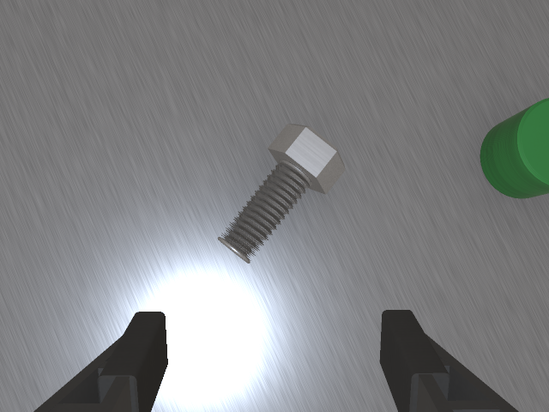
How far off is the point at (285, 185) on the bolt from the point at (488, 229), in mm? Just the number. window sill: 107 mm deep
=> 111
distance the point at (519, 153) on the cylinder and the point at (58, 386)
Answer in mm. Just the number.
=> 240
